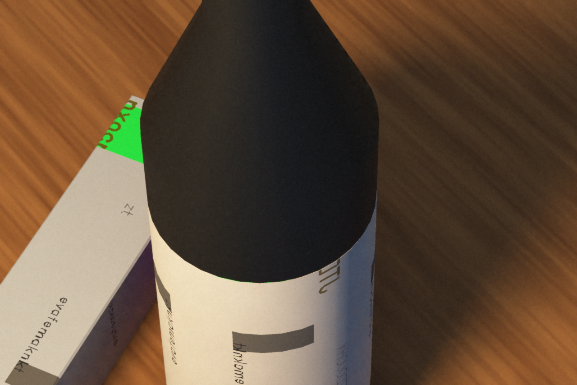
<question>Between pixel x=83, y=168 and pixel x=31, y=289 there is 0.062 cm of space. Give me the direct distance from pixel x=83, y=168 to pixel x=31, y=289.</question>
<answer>0.062 cm can't be right. It looks like about 0.062 meters.</answer>
